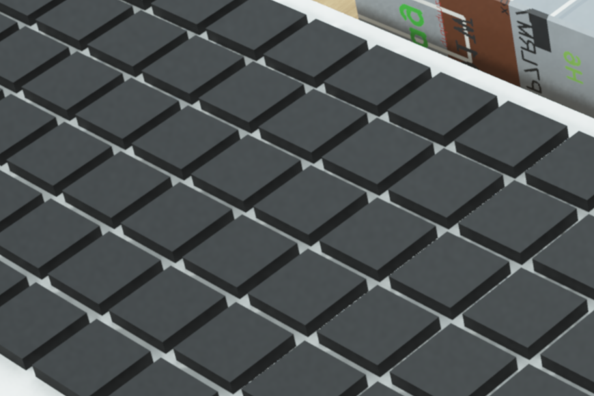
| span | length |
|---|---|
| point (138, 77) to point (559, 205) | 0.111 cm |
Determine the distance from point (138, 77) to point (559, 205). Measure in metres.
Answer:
Roughly 0.111 m. The 0.111 cm figure must have the wrong number or unit.
